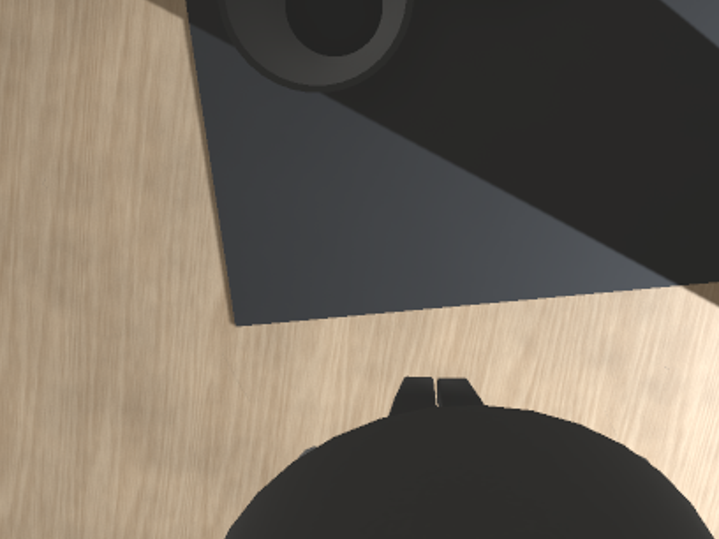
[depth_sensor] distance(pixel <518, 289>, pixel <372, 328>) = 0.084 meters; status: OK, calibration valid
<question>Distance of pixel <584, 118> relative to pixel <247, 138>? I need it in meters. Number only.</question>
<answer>0.177</answer>
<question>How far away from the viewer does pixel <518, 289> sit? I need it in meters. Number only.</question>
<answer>0.473</answer>
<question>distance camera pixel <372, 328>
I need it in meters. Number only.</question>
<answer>0.485</answer>
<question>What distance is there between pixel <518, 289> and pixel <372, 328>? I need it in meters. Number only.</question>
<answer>0.084</answer>
